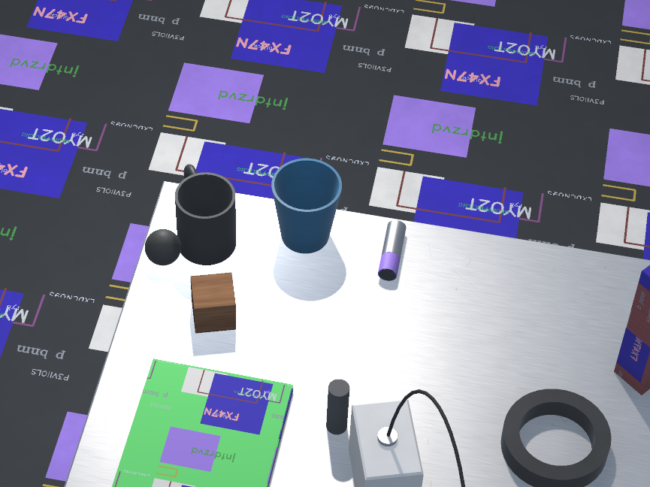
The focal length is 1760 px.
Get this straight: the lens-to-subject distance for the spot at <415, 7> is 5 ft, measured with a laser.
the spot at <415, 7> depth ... 5 ft.
